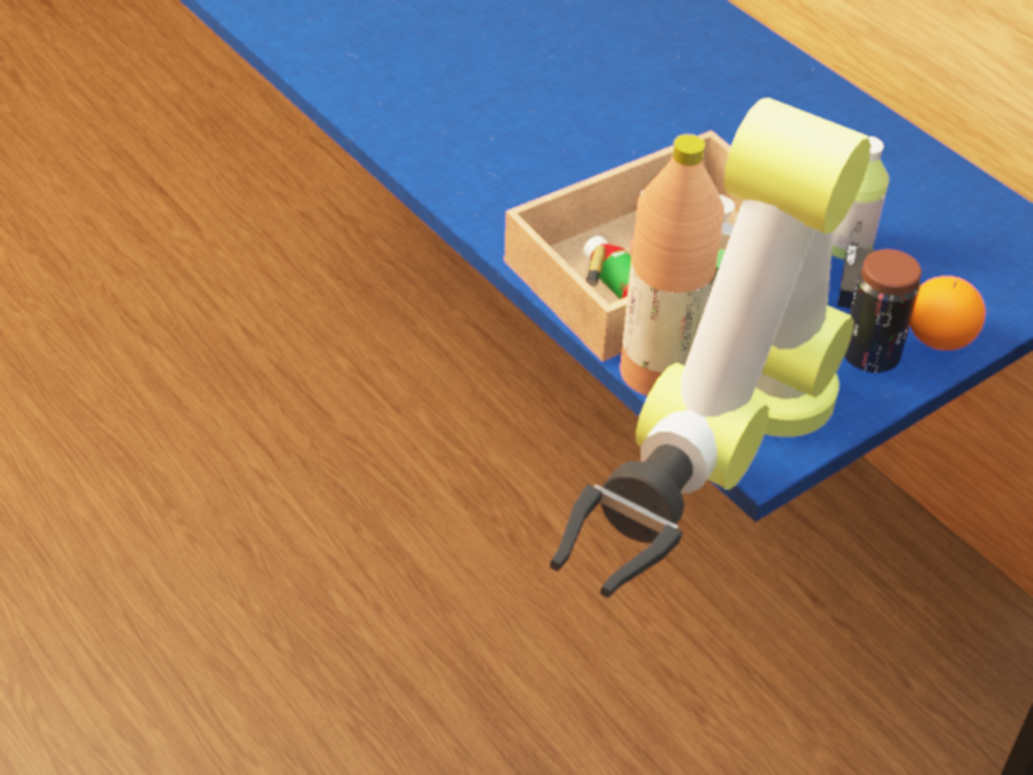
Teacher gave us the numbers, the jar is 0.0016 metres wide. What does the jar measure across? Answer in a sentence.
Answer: It looks closer to 0.06 metres, so I'd double-check that 0.0016 metres.
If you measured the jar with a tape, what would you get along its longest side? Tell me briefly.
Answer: Roughly 0.14 metres at its longest.
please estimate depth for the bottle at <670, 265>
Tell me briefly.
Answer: 1.67 metres.
